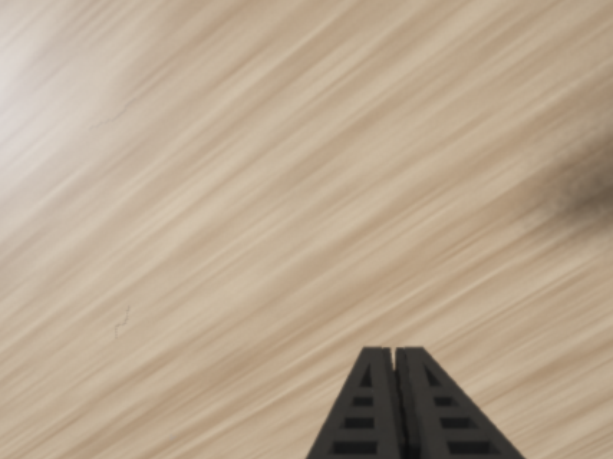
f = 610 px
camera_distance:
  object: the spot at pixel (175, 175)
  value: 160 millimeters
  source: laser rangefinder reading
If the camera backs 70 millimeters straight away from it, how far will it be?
230 millimeters
